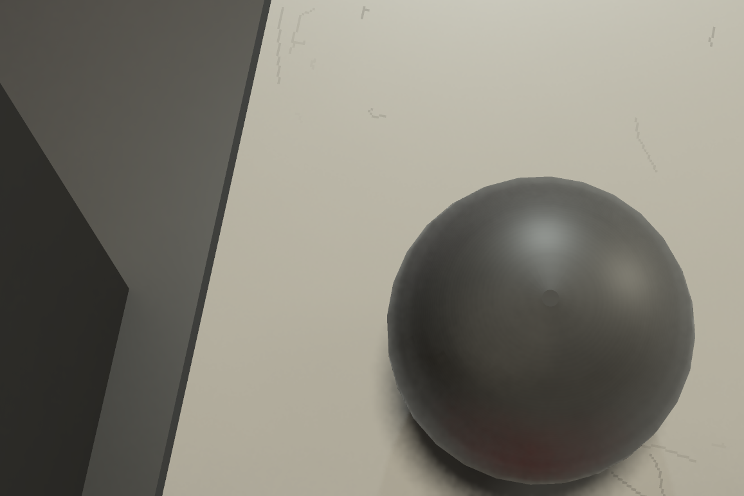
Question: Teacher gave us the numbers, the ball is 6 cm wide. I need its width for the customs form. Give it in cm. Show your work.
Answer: Physical size = 6.0 cm (your figure)
So the width is 6.0 cm.
